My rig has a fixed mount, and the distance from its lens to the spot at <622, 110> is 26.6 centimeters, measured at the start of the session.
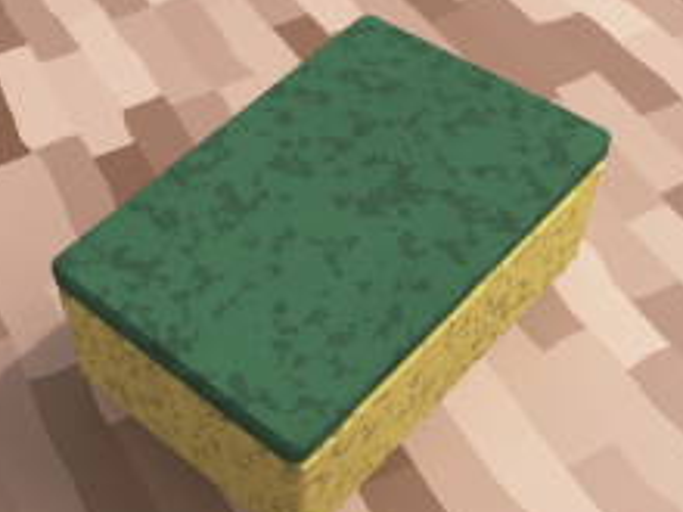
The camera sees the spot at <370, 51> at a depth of 22.4 centimeters.
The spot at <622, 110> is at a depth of 26.6 centimeters.
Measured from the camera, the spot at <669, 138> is 26 centimeters away.
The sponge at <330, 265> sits 18.8 centimeters from the camera.
